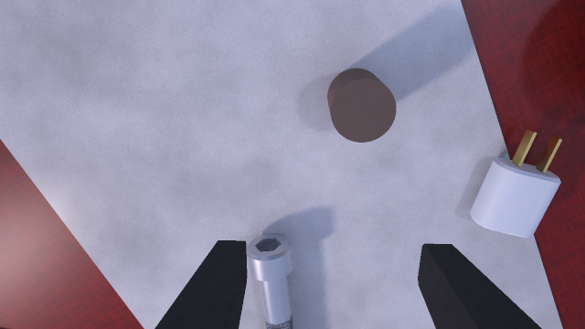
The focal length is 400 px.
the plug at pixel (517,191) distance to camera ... 193 mm
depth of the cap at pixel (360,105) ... 168 mm
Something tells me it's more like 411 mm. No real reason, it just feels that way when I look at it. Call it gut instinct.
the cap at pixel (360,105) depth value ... 168 mm
